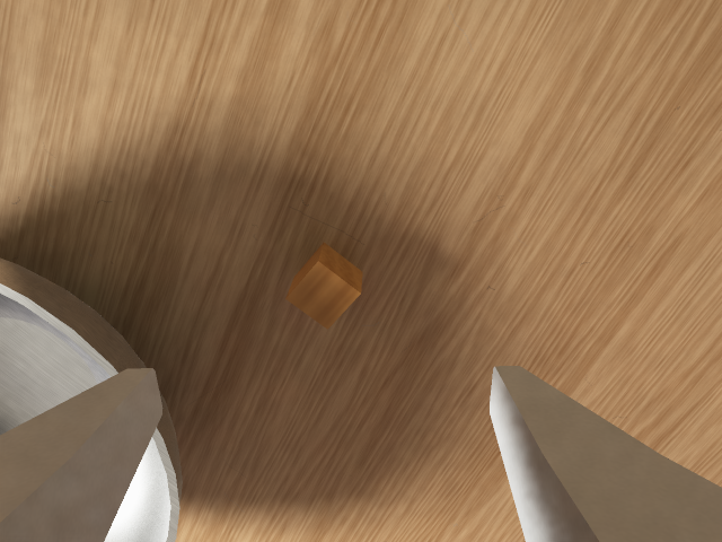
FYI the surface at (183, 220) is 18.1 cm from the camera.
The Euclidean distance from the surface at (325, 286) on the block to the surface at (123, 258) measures 7.9 cm.
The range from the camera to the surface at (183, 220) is 18.1 cm.
